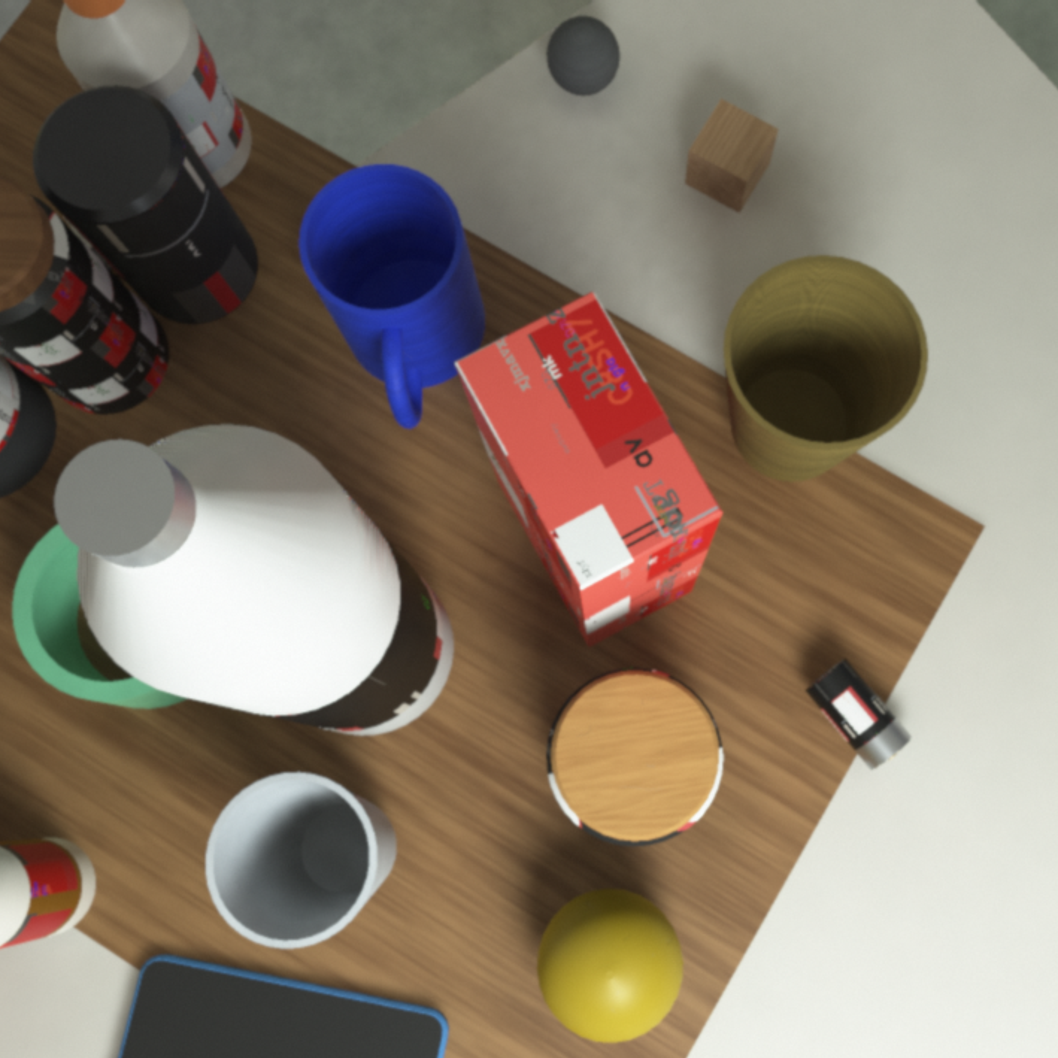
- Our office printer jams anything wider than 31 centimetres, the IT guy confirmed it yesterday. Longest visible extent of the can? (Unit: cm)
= 12.7
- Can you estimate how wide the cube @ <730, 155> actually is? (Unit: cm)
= 3.9
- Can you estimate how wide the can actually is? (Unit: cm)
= 6.3
